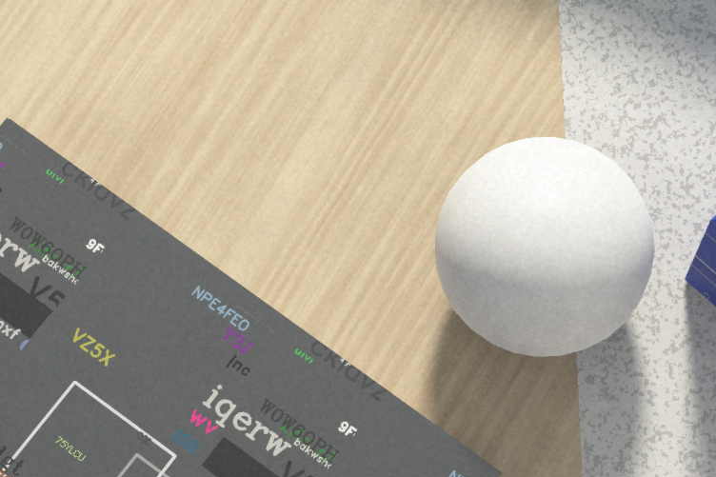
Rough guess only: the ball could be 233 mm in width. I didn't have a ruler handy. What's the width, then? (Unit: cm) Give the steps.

Depth ≈ 40.3 cm
Edges: (435, 247), (653, 247)
Span in pixels = 653 − 435 = 218 px
Focal length ≈ 2110 px
Actual span = depth × span in pixels ÷ focal length = 40.3 × 218 ÷ 2110 = 4.2 cm
